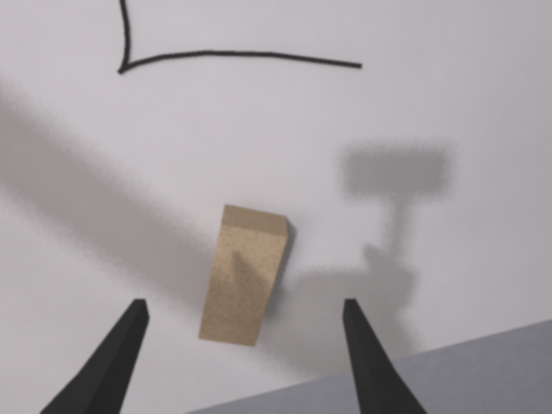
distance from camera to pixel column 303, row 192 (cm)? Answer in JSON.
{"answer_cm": 29}
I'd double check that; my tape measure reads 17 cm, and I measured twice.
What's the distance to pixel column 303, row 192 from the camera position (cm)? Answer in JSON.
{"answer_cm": 17}
